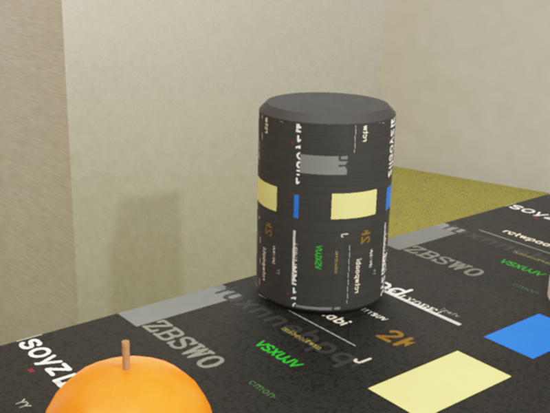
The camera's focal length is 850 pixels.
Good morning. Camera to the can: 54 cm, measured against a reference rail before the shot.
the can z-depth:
54 cm.
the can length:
15.4 cm.
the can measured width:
8.9 cm.
